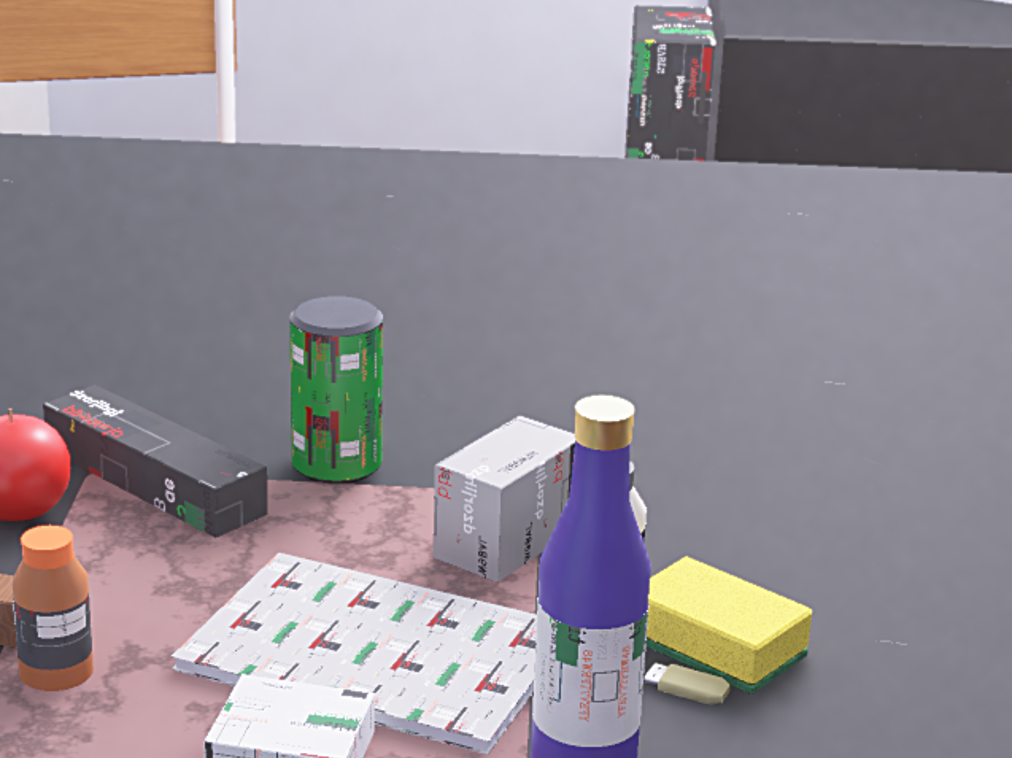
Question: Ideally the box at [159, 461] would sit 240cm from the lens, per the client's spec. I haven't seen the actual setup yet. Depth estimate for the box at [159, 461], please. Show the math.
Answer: Real size ~ 5.9 cm
Endpoints: (137, 496), (173, 423)
Size in the image = sqrt((173 - 137)**2 + (496 - 423)**2) = 81 px
Focal length ~ 2090 px
Depth = focal length * real size / size in the image = 2090 * 5.9 / 81 = 152.2 cm
